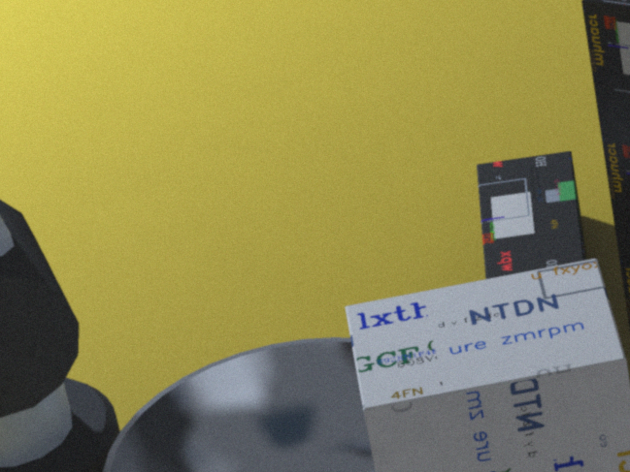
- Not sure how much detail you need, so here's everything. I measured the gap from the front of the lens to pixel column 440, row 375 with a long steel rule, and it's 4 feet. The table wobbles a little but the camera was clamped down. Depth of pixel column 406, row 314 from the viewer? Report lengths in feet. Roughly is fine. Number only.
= 4
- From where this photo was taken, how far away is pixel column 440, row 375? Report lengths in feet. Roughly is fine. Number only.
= 4
